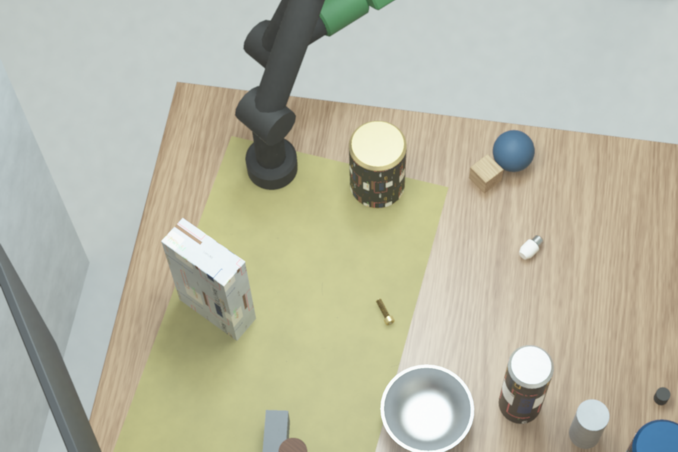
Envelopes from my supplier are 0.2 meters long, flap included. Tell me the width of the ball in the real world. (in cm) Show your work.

Distance from the camera ≈ 174.0 cm
Opposite edges: (499, 165), (528, 136)
Apparent size = √((528 - 499)² + (165 - 136)²) = 41 px
Focal length ≈ 1310 px
Real size = distance from the camera × apparent size / focal length = 174.0 × 41 / 1310 = 5.4 cm
